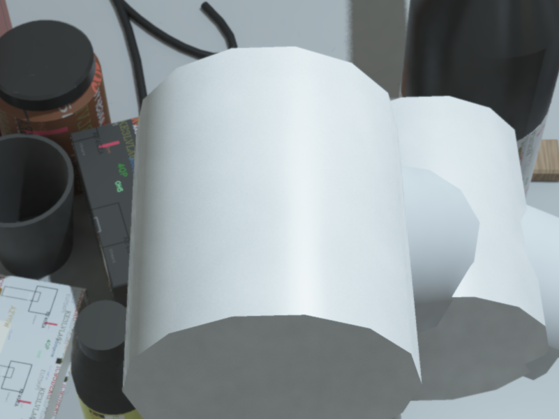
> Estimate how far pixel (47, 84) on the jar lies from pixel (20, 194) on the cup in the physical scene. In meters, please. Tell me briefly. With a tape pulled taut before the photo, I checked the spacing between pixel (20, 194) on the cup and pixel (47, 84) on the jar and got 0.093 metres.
It comes to 0.093 metres.
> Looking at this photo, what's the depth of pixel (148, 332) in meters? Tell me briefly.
That's 0.423 metres.
